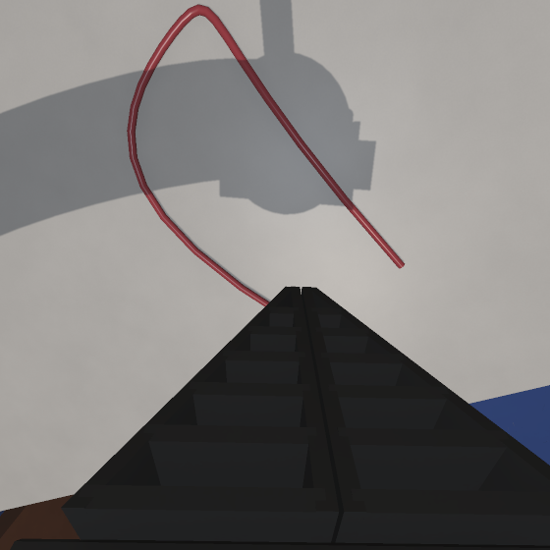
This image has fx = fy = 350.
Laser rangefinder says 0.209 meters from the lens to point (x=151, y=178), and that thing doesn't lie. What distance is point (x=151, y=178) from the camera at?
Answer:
0.209 meters
